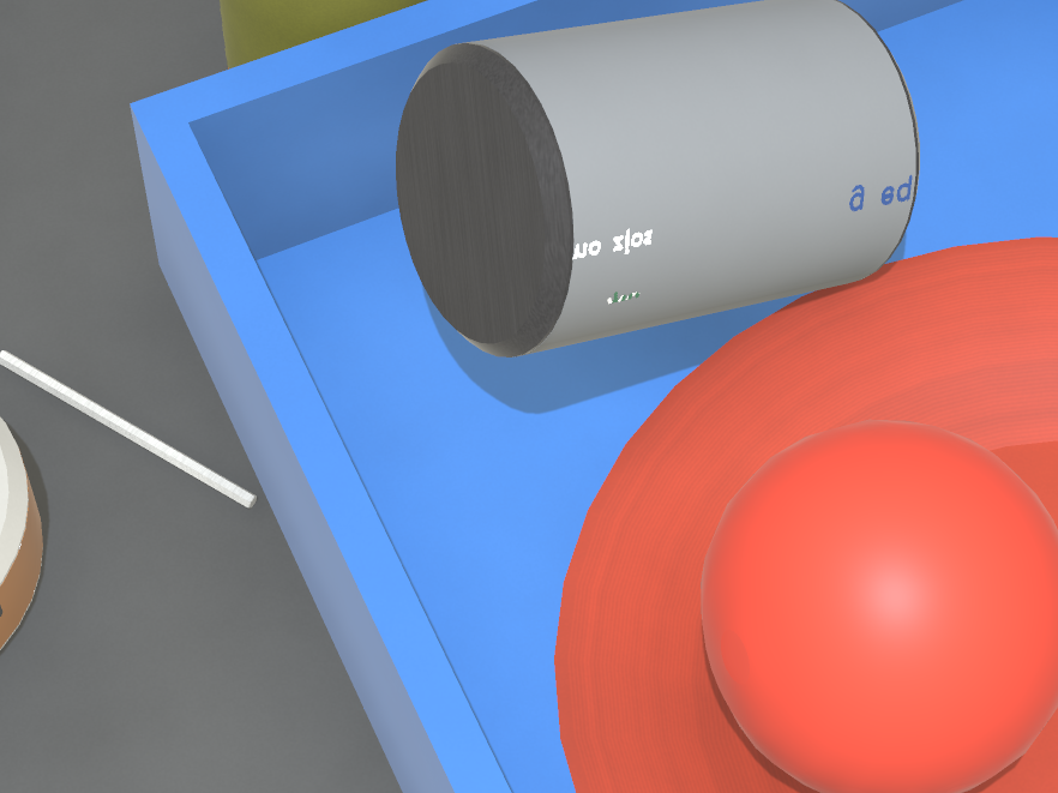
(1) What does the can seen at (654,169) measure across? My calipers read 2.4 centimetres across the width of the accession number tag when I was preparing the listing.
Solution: approximately 7 centimetres
